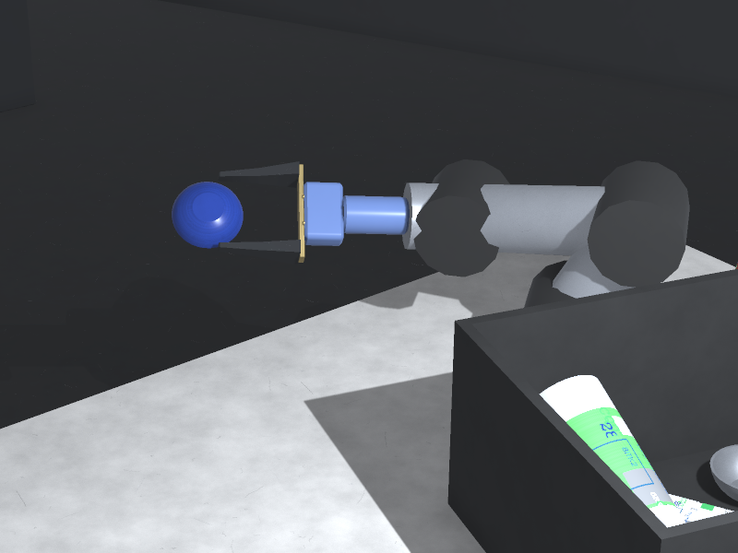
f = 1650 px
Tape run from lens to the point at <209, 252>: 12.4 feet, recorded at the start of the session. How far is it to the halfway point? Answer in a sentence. It works out to 6.2 feet.
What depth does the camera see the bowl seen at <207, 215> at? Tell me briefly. 6.3 feet from the camera.
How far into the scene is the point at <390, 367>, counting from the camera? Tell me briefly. 6.6 feet from the camera.
